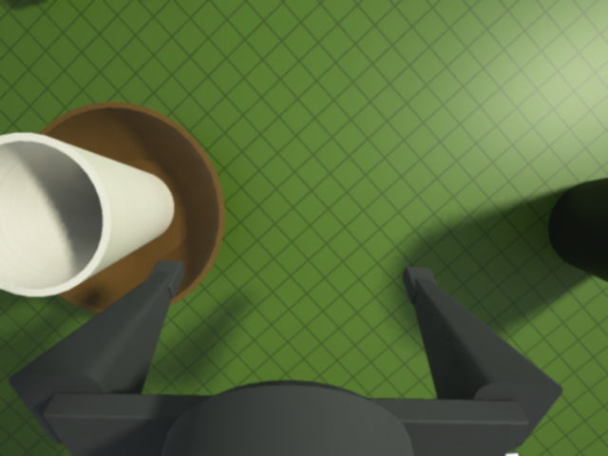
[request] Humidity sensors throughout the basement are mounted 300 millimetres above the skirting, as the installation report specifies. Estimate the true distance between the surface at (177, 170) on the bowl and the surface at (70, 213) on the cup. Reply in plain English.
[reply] Close to 64 millimetres.
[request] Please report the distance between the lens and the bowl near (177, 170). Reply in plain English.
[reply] About 225 millimetres.
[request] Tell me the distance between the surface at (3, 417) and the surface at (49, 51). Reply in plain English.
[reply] Around 257 millimetres.
